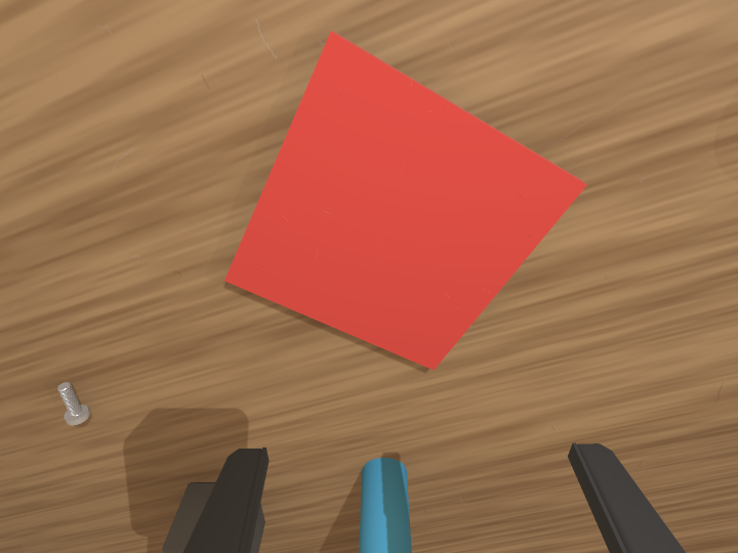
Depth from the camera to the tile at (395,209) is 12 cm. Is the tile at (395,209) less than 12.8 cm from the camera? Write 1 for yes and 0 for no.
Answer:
1
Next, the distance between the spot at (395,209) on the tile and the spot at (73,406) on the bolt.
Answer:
14 cm.
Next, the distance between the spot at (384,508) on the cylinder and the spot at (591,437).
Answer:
8.6 cm.
